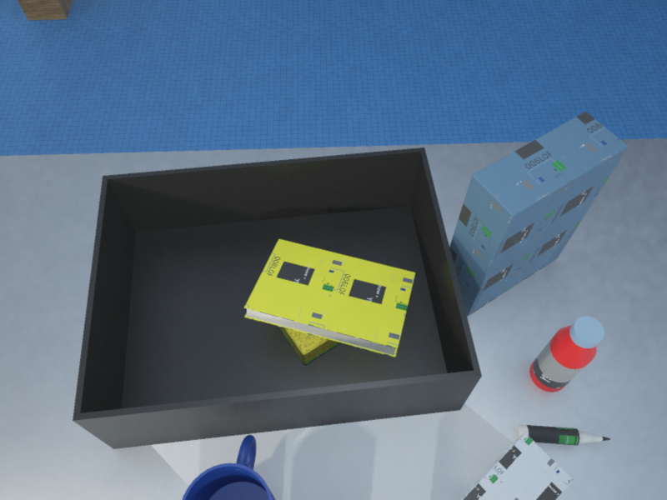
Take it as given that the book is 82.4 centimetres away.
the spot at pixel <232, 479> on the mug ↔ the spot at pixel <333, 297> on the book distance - 27.5 centimetres
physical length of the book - 21.3 centimetres
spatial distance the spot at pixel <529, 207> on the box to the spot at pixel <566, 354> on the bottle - 20.6 centimetres
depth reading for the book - 82.4 centimetres
